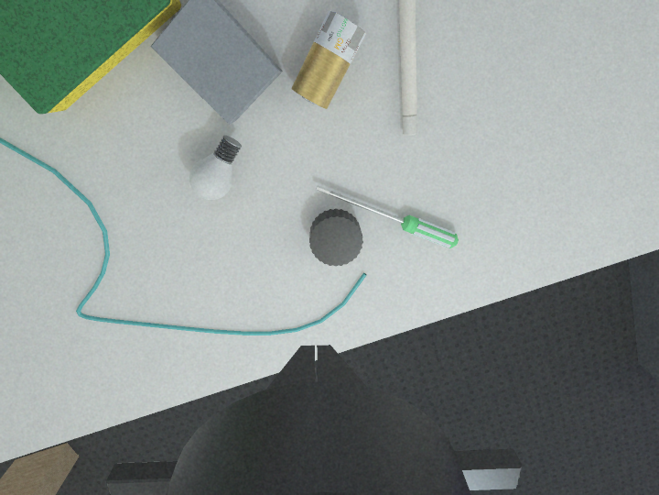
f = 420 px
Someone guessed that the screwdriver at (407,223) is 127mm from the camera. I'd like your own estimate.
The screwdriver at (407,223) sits 305mm from the camera.
